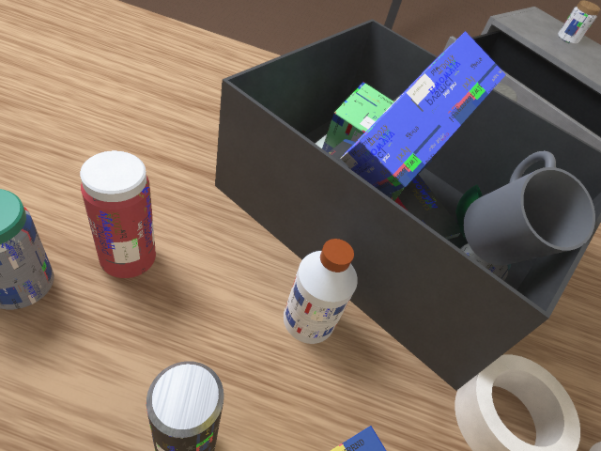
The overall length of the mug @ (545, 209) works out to 13 centimeters.
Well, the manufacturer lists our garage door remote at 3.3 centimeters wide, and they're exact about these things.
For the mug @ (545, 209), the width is 8 centimeters.
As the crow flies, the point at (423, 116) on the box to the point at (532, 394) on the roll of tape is 32 centimeters.
